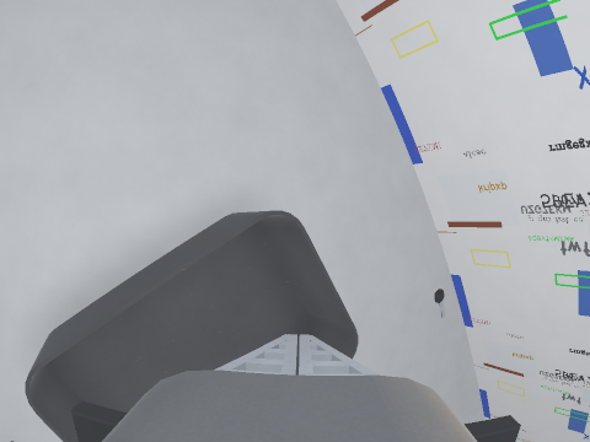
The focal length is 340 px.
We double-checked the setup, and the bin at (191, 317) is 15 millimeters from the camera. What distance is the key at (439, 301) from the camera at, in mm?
~443 millimeters.
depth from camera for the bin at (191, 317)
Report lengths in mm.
That 15 millimeters doesn't fit this picture. I'd estimate 278 millimeters.
